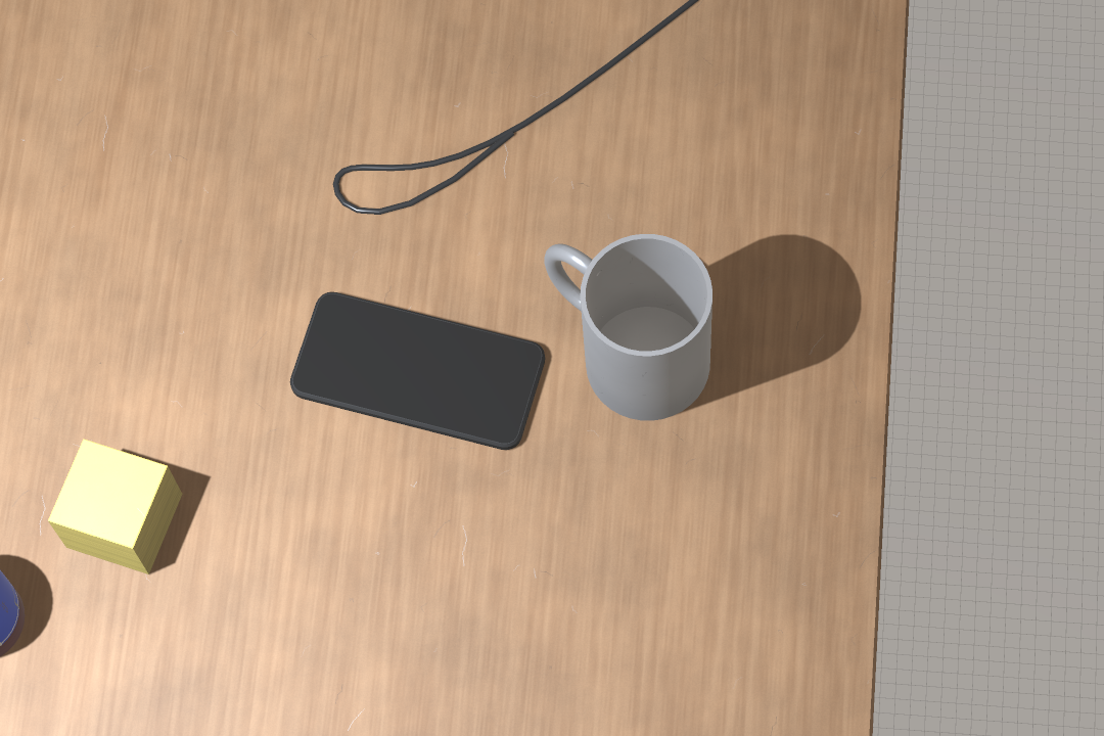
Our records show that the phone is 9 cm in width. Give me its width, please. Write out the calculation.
Physical span ≈ 9.0 cm (your figure)
So the width is 9.0 cm.
